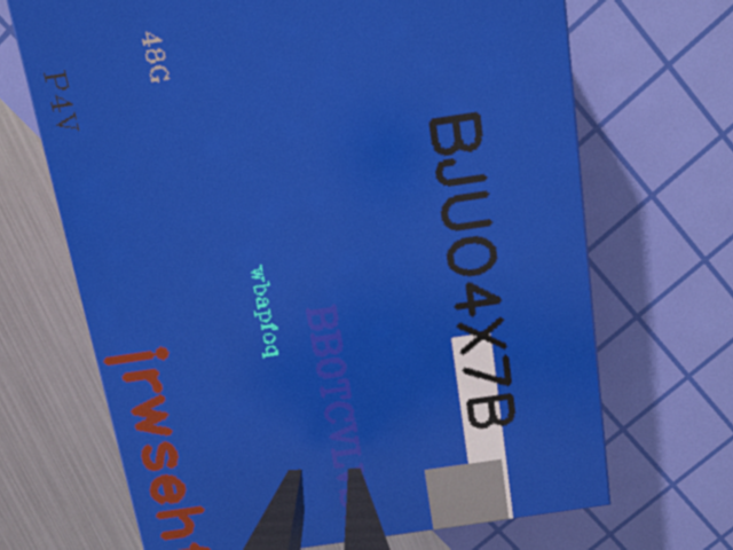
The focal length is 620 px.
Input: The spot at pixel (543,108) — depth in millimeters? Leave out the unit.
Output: 136
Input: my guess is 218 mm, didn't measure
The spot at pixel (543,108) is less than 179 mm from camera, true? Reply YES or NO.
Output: YES.
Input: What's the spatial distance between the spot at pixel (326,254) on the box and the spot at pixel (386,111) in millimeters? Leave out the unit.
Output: 35
